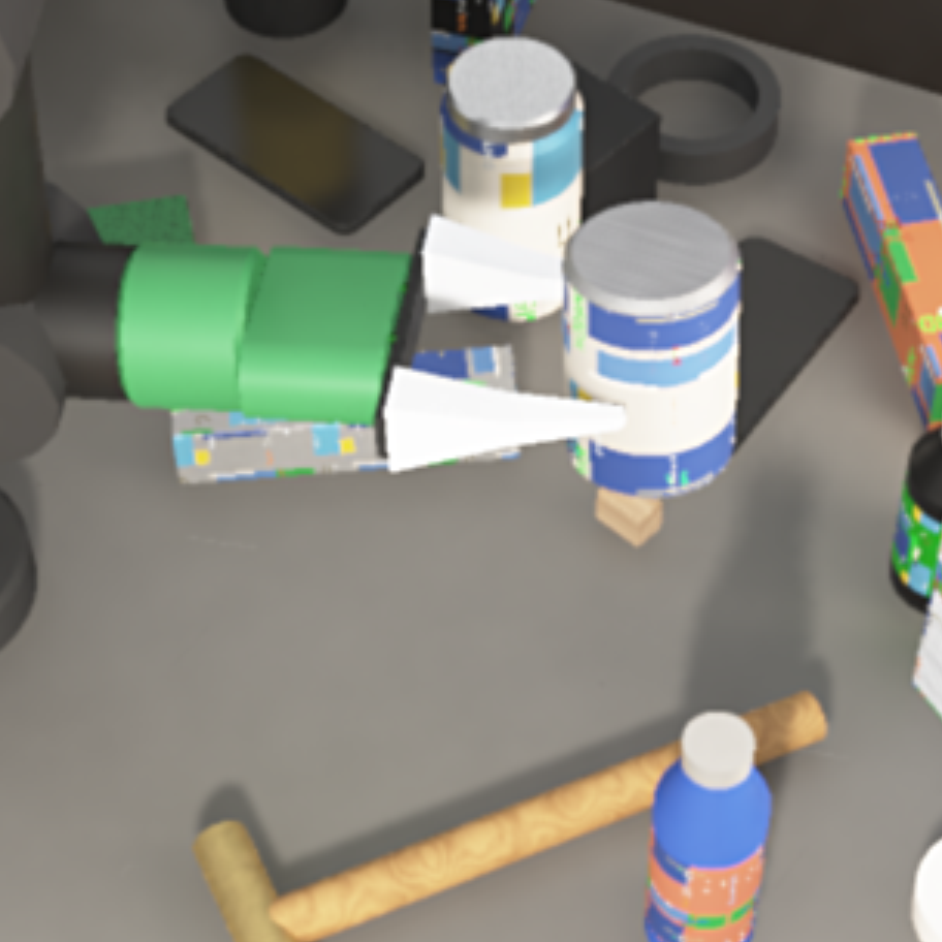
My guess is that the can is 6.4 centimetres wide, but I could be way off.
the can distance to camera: 107.7 centimetres
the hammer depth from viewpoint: 121 centimetres
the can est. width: 7.1 centimetres
